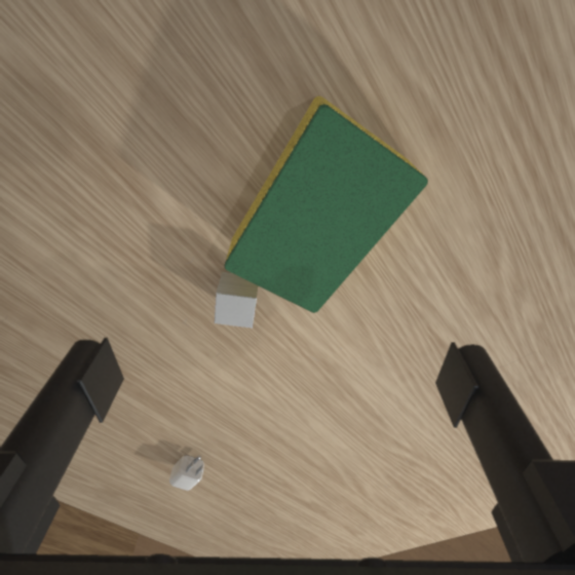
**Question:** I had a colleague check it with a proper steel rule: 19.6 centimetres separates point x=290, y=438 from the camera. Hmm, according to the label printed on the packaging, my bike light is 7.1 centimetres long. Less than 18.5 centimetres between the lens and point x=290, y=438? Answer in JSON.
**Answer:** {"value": false}

